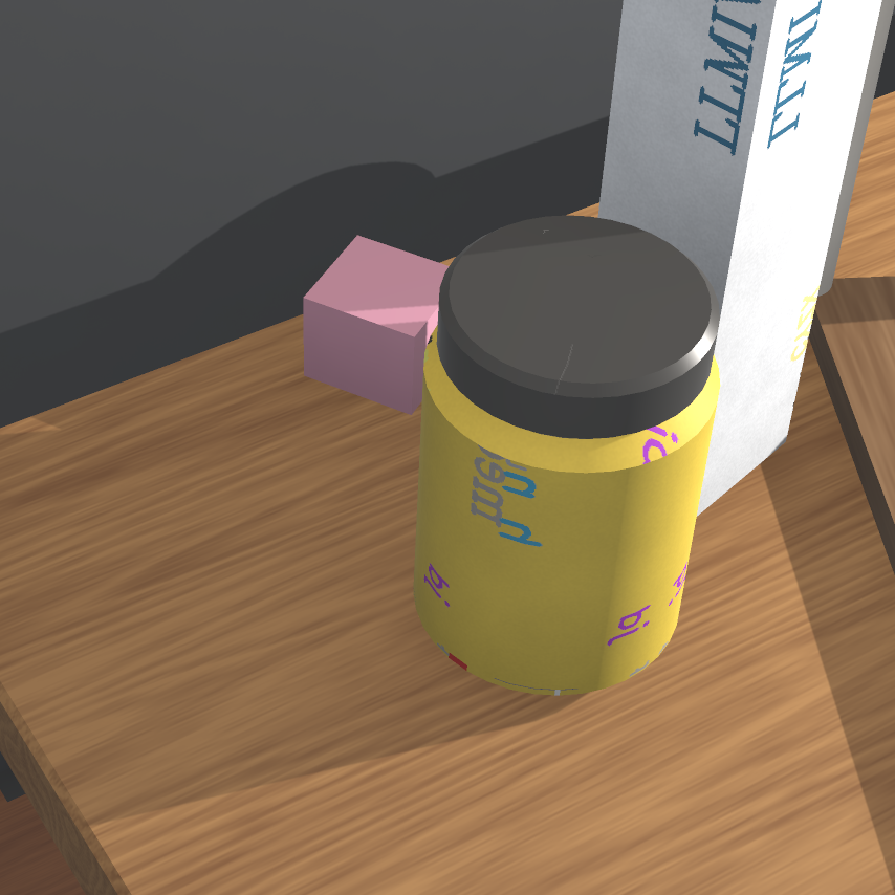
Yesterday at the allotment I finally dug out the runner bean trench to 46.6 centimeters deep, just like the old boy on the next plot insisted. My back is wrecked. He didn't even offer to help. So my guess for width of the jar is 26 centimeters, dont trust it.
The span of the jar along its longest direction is 10.6 centimeters.
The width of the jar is 6 centimeters.
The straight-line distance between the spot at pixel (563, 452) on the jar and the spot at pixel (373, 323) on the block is 11.8 centimeters.
